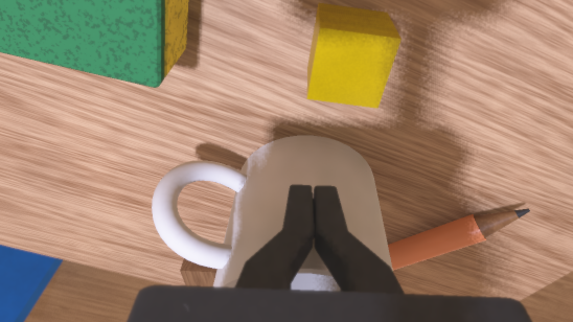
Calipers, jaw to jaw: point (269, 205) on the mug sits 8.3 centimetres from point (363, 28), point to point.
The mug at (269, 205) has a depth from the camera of 15.4 centimetres.
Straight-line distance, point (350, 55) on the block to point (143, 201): 17.4 centimetres.
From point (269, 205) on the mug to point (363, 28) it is 8.3 centimetres.
